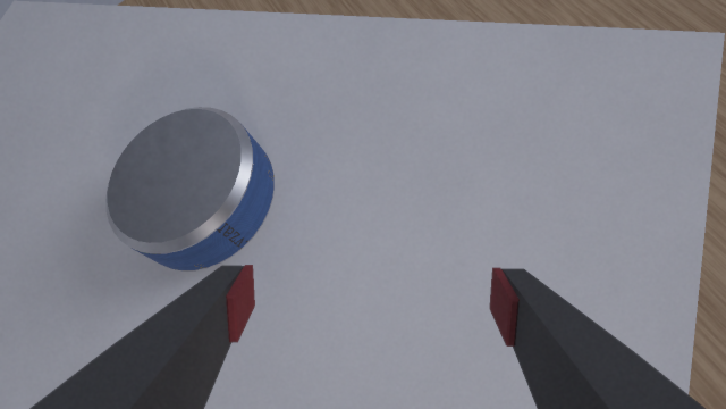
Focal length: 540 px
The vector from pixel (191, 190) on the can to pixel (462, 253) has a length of 136 mm.
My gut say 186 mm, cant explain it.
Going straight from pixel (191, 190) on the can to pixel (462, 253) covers 136 mm.
